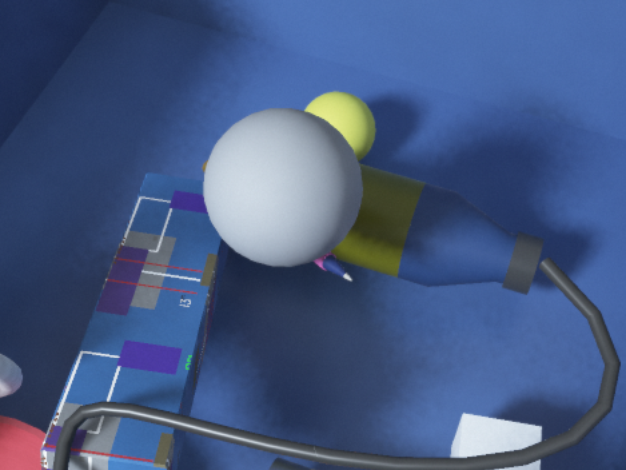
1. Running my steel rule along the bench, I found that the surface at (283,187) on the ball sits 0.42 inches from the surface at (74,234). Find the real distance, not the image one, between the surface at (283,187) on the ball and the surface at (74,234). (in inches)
That 0.42 inches doesn't fit this picture. I'd estimate 7.5 inches.
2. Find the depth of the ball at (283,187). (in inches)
About 14.7 inches from the camera.
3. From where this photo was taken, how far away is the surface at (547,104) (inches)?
Close to 22.6 inches.
